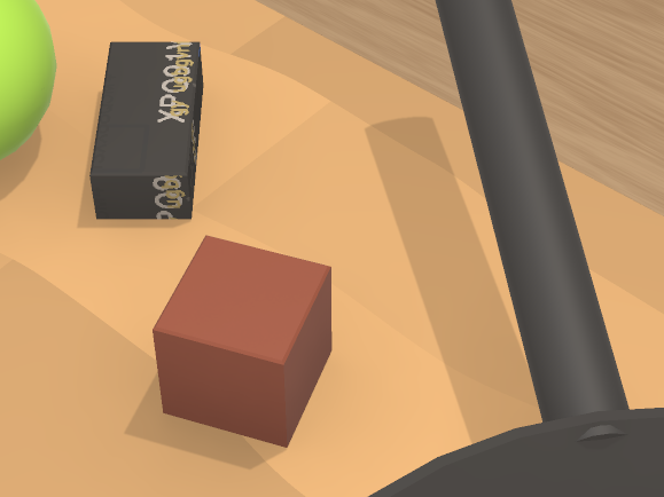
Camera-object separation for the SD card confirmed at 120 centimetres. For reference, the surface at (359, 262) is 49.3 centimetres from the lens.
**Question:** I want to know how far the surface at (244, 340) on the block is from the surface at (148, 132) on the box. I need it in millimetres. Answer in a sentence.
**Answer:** A straight line from the surface at (244, 340) on the block to the surface at (148, 132) on the box would be 106mm long.

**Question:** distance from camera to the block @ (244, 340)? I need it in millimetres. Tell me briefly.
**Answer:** The camera sees the block @ (244, 340) at a depth of 423mm.

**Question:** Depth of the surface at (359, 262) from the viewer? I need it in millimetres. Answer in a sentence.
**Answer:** In camera coordinates, the surface at (359, 262) has a depth of 493mm.

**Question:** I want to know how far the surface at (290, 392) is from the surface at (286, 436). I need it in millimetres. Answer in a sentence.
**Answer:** Taking depth into account, the surface at (290, 392) and the surface at (286, 436) are 15mm apart.

